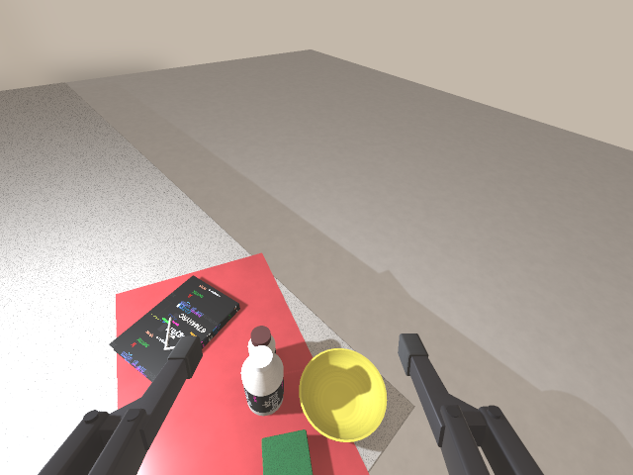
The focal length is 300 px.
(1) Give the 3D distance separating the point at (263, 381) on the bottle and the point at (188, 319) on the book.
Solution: roughly 9.2 in
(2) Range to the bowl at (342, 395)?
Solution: roughly 19.2 in
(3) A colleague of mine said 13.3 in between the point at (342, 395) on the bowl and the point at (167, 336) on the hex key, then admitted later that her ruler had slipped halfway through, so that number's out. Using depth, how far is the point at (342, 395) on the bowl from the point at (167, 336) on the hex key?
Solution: roughly 12.4 in
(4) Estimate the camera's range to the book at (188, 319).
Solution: roughly 21.7 in
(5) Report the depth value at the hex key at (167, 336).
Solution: roughly 20.4 in
